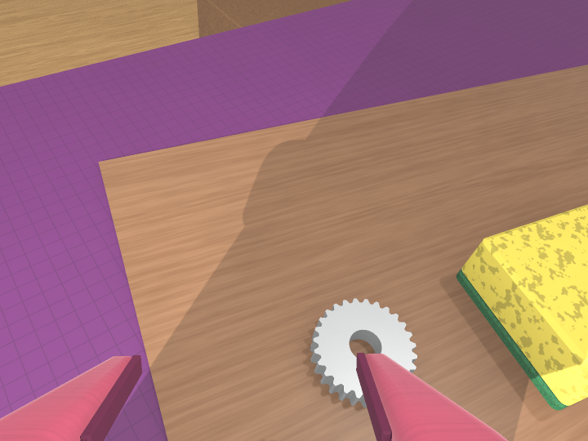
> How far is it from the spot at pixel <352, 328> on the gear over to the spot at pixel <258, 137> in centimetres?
14.1
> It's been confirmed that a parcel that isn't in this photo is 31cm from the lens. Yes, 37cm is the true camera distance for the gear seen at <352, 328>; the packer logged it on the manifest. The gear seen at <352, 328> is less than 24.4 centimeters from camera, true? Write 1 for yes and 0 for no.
0
